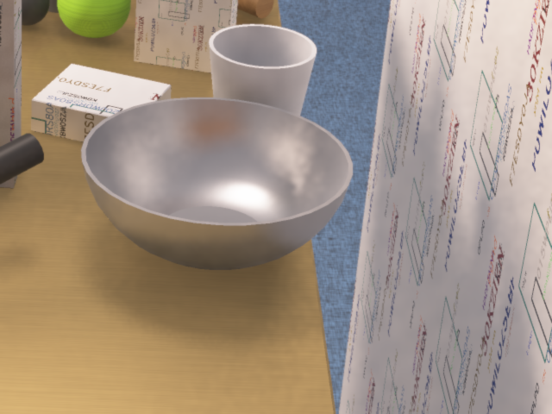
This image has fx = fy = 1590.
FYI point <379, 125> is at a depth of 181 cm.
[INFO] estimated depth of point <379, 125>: 181 cm
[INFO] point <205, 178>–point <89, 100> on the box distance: 13 cm
